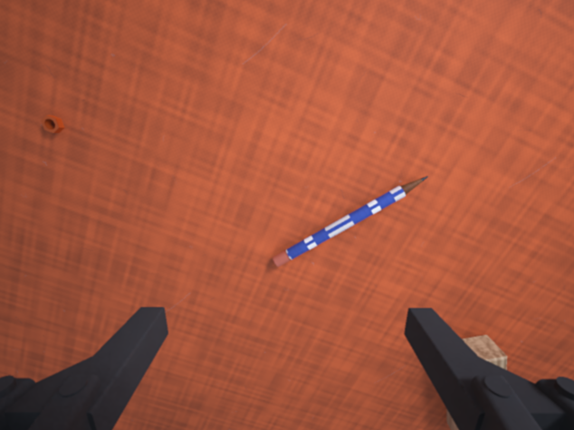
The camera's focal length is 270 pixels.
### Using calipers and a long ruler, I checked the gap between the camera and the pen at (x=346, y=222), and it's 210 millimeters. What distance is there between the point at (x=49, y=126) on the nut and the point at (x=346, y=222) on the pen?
226 millimeters

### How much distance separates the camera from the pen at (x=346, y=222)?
210 millimeters

